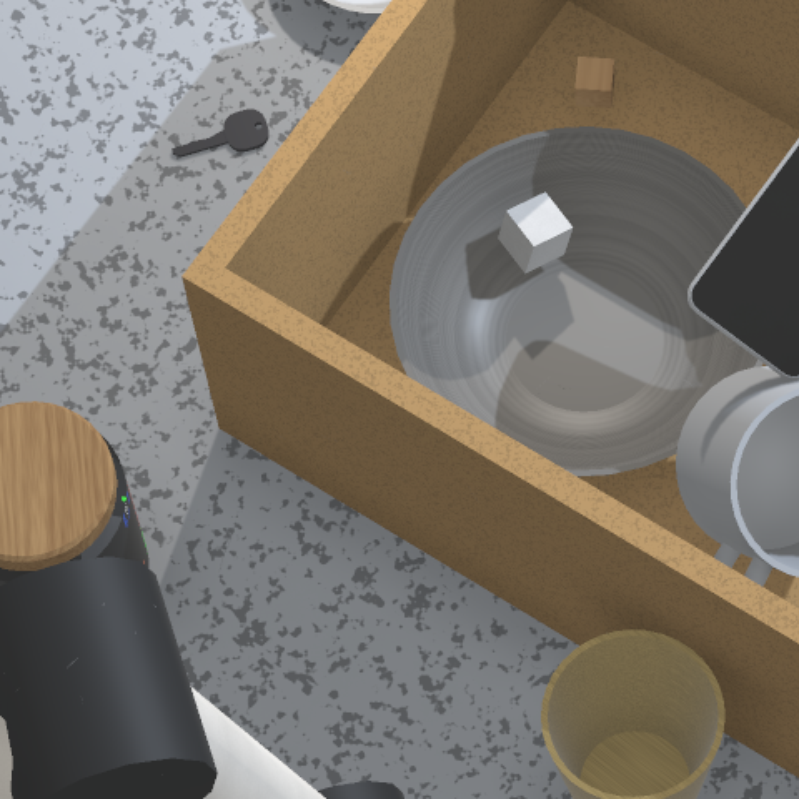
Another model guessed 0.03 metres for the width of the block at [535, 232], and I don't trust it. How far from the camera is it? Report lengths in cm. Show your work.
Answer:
Physical size ≈ 3.1 cm
Edges: (510, 251), (560, 212)
Apparent size = √((560 - 510)² + (251 - 212)²) = 63 px
Focal length ≈ 4340 px
Depth = focal length · physical size / apparent size = 4340 · 3.1 / 63 = 213.6 cm
